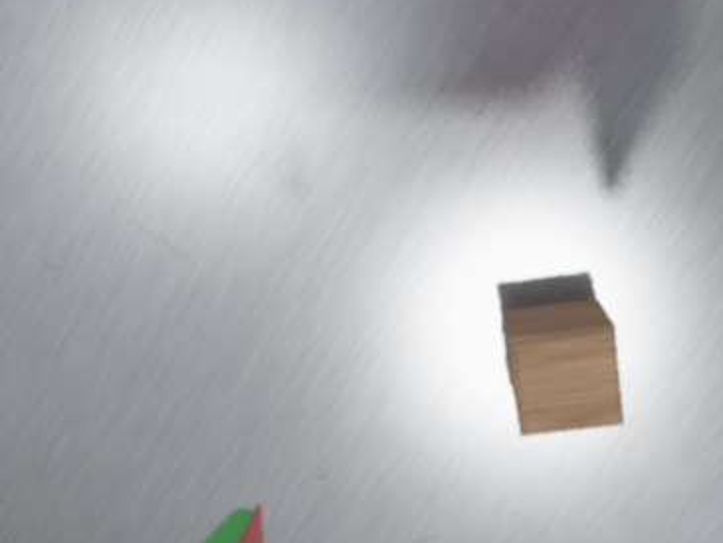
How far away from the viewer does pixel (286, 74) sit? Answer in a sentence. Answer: Along the camera's viewing axis, pixel (286, 74) is 19.8 centimetres out.
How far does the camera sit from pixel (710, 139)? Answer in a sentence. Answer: Along the camera's viewing axis, pixel (710, 139) is 18.9 centimetres out.
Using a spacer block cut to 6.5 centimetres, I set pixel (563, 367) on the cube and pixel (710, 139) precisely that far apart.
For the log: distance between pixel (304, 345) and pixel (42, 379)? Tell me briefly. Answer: Straight-line distance, pixel (304, 345) to pixel (42, 379): 6.6 centimetres.
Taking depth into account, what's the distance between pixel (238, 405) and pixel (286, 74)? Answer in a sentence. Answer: Pixel (238, 405) and pixel (286, 74) are 8.4 centimetres apart.
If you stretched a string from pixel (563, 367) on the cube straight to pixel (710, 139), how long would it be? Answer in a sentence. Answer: The distance from pixel (563, 367) on the cube to pixel (710, 139) is 6.5 centimetres.
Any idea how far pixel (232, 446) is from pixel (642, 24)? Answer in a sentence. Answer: Measured in 3D, the distance from pixel (232, 446) to pixel (642, 24) is 14.5 centimetres.
